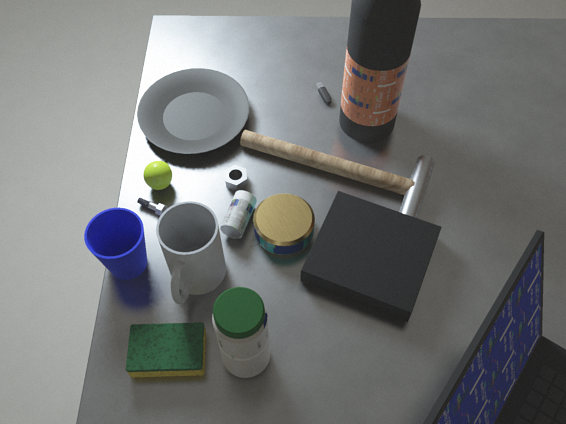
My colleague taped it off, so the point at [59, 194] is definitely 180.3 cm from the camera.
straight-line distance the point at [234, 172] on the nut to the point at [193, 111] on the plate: 14.4 cm
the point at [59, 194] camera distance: 180.3 cm
